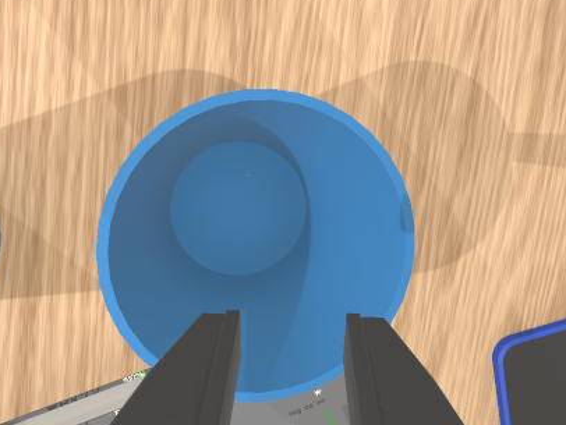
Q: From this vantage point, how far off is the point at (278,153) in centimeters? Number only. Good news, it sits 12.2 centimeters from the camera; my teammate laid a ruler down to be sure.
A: 12.2
